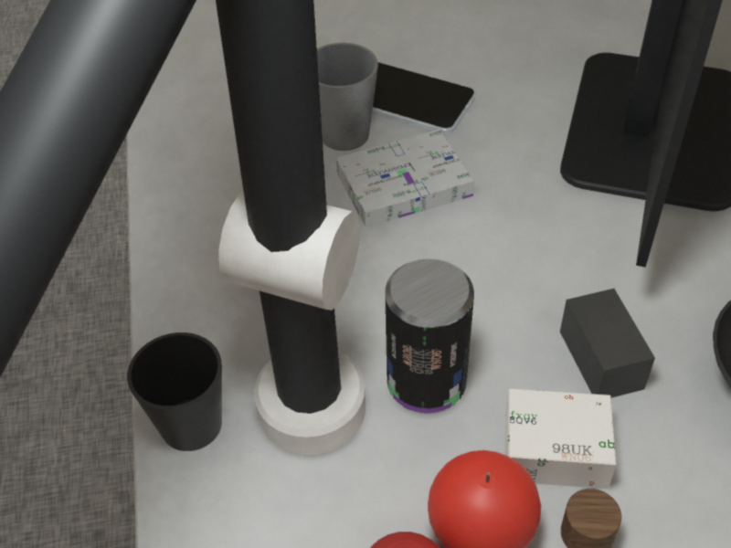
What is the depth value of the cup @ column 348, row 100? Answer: ~93.4cm.
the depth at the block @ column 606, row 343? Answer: ~76.6cm.
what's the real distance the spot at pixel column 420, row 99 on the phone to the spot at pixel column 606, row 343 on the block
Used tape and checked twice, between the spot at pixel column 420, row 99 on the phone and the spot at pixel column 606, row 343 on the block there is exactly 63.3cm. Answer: 63.3cm.
